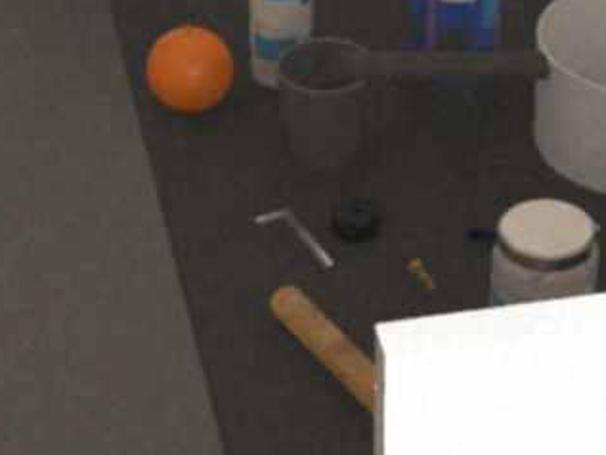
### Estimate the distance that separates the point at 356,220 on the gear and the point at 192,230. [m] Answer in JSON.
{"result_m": 0.13}

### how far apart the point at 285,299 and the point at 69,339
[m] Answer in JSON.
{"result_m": 1.05}

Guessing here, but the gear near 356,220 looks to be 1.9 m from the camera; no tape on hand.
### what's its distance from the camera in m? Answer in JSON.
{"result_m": 1.79}

